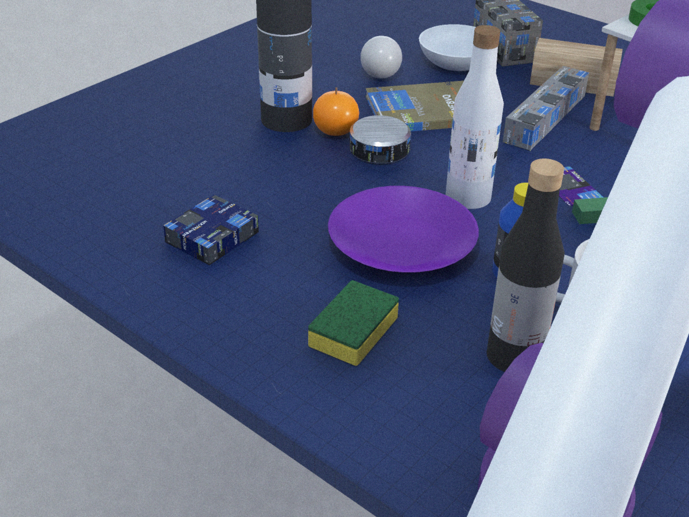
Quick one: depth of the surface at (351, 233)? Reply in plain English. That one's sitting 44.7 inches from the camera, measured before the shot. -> You said it's 44.7 inches.
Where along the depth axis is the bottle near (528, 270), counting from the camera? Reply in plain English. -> Depth: 34.4 inches.
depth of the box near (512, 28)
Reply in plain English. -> The depth is 59.1 inches.
